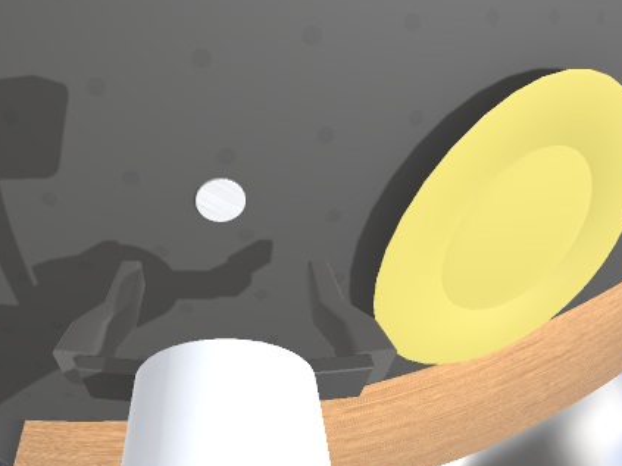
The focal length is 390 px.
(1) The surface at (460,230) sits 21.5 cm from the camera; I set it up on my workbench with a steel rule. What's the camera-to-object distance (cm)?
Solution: Depth: 21.5 cm.
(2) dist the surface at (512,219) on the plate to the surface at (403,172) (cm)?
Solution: It comes to 9.1 cm.
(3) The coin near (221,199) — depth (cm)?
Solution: 17 cm from the camera.
